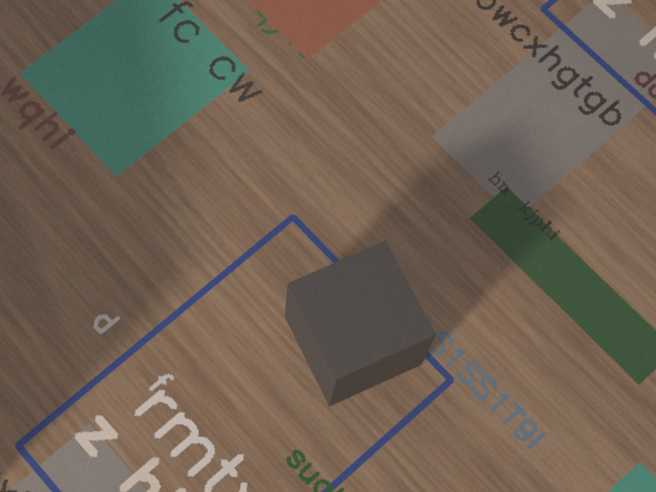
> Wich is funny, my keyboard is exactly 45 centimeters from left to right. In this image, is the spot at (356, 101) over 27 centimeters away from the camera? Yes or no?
yes
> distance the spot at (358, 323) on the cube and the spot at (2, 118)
11 centimeters
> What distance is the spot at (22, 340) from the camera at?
31 centimeters
